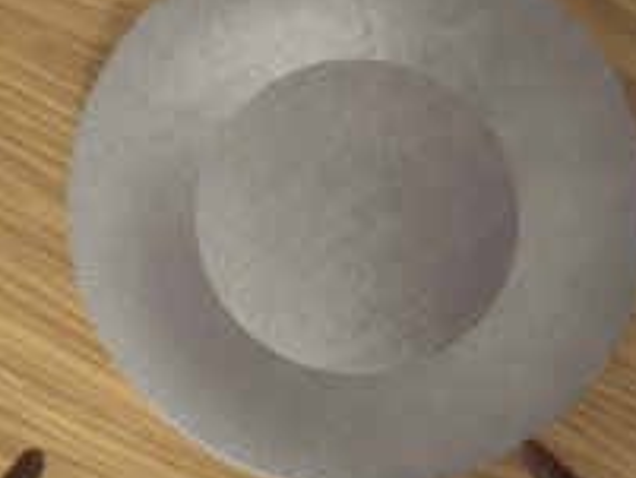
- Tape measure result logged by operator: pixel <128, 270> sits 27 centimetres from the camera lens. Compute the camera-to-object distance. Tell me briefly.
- Using the given value, 27 centimetres.
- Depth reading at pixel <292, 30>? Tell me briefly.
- 24.5 centimetres.
